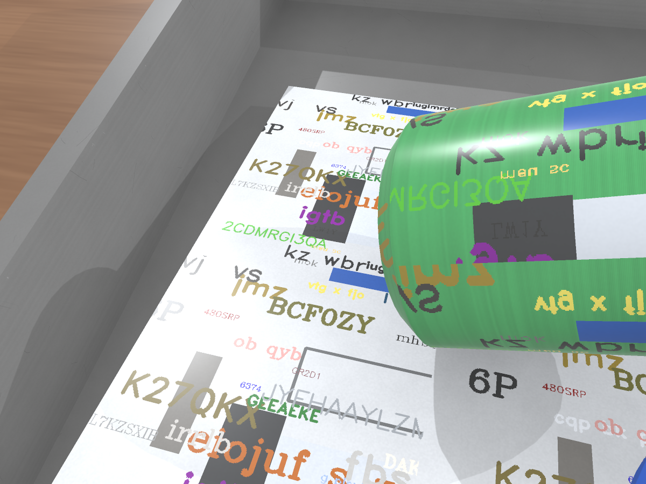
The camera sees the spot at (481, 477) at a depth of 154 millimeters.
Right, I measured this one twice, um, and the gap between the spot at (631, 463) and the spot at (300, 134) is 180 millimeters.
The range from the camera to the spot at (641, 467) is 122 millimeters.
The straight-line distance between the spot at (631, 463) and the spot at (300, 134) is 180 millimeters.
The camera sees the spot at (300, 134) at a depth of 256 millimeters.
